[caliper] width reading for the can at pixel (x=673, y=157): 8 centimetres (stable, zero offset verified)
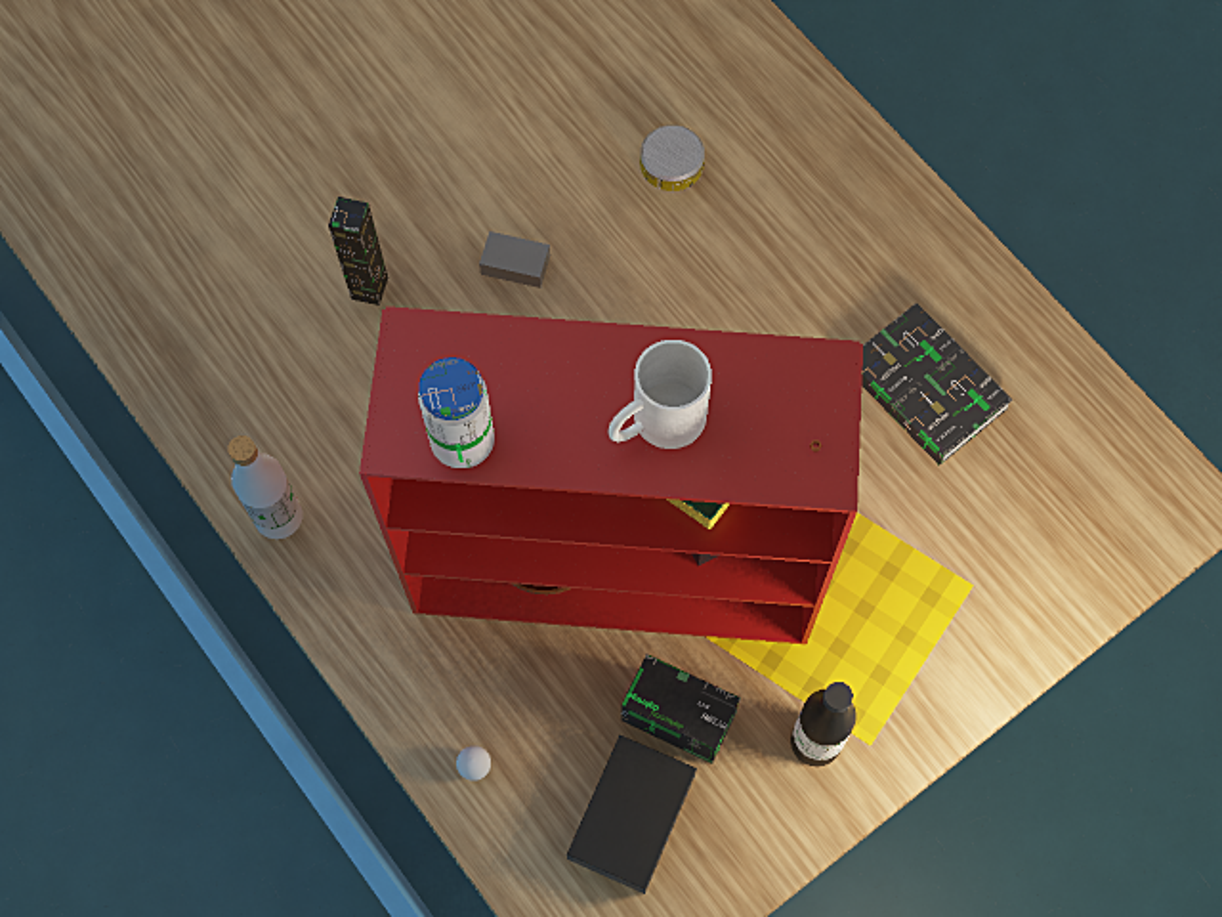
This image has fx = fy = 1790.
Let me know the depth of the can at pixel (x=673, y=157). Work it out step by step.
Physical size ~ 8.0 cm (as stated)
Endpoints: (640, 157), (703, 157)
Size in the image = 703 - 640 = 63 px
Distance from the camera = focal length * physical size / size in the image = 1790 * 8.0 / 63 = 227.3 cm
